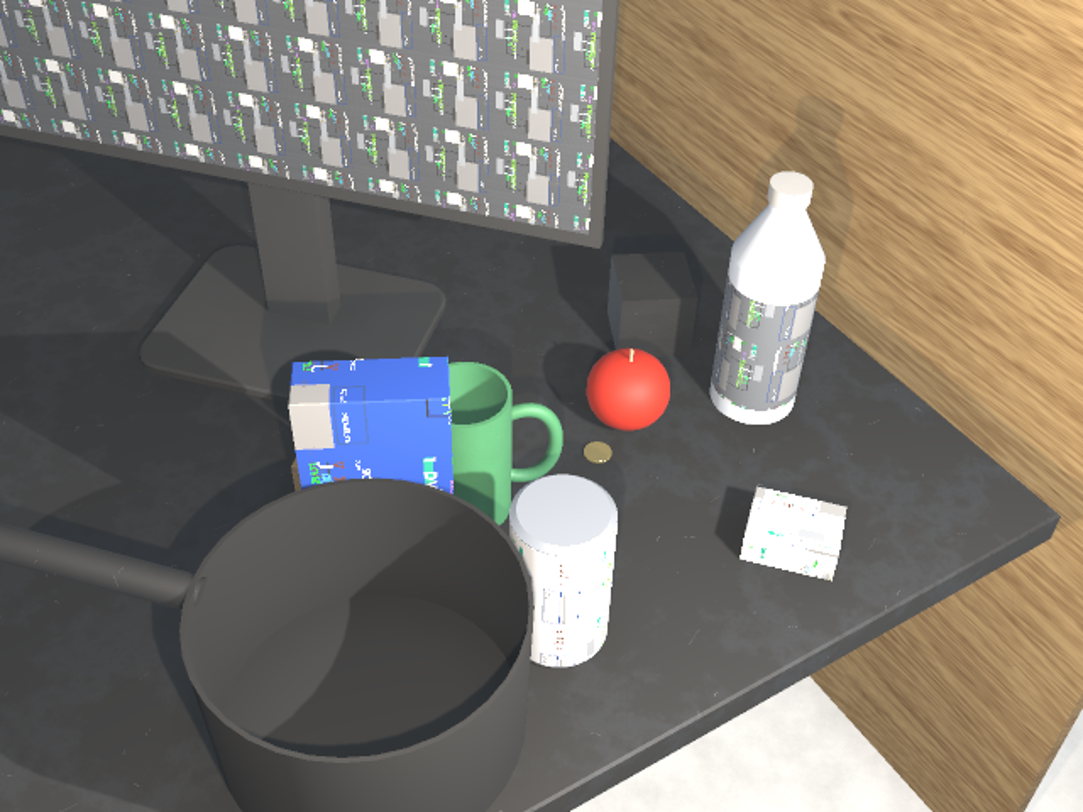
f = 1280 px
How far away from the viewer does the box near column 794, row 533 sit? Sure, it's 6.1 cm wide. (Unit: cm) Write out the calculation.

Physical size ≈ 6.1 cm (as stated)
Edges: (749, 523), (840, 543)
Size in the image = √((840 − 749)² + (543 − 523)²) = 93 px
Distance from the camera = focal length × physical size ÷ size in the image = 1280 × 6.1 ÷ 93 = 84.0 cm
